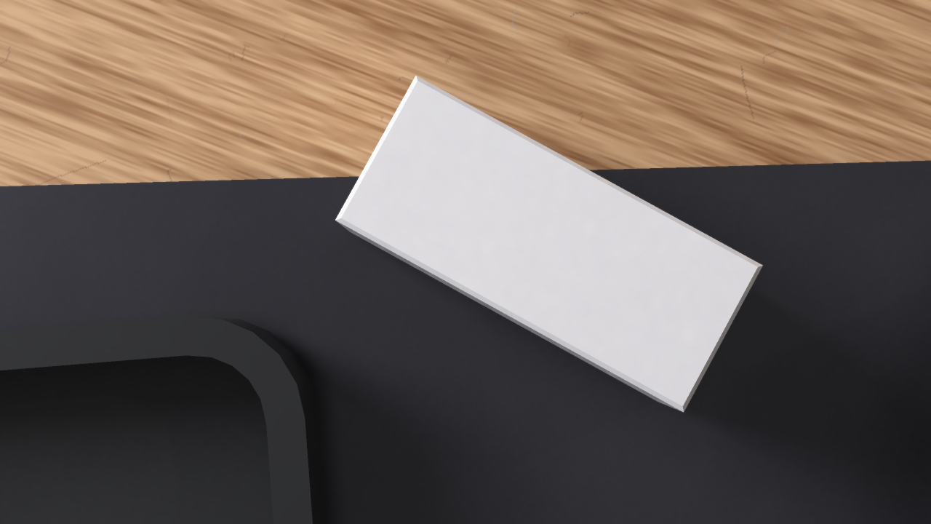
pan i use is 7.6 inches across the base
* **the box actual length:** 2.7 inches
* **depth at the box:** 8.4 inches
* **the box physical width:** 1.2 inches
